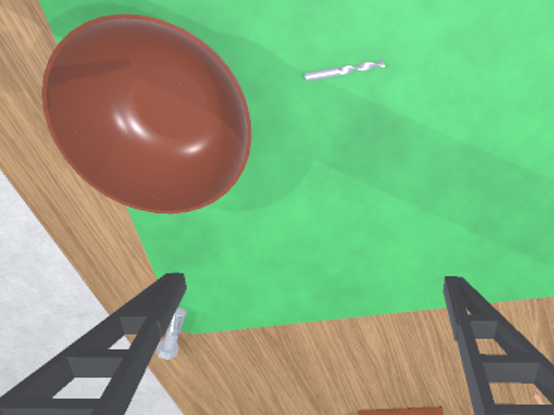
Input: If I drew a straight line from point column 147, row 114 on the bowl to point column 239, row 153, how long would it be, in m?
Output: 0.087 metres
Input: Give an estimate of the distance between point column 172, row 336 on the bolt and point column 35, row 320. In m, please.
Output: 1.238 metres
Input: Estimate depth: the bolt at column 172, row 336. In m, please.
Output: 0.521 metres
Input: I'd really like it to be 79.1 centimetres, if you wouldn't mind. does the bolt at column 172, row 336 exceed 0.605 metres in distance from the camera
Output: no
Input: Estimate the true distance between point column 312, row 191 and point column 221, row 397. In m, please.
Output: 0.291 metres
